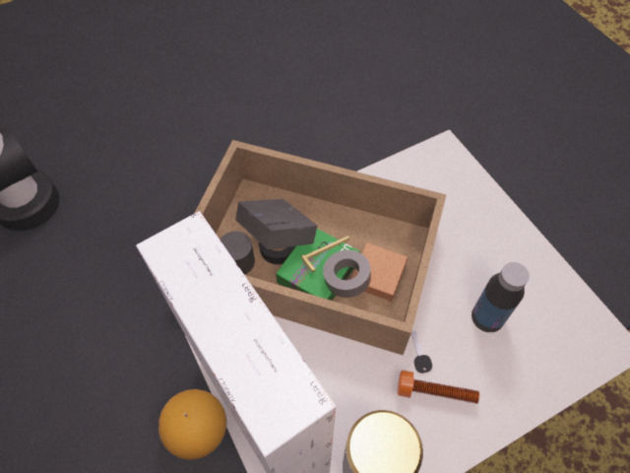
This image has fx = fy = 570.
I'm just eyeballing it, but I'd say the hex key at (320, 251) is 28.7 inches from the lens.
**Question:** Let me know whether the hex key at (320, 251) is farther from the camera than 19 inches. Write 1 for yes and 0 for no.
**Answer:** 1

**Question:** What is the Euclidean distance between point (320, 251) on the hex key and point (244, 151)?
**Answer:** 7 inches

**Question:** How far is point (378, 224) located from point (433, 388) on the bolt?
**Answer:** 9.6 inches

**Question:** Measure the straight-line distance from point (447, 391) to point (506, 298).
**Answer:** 5 inches

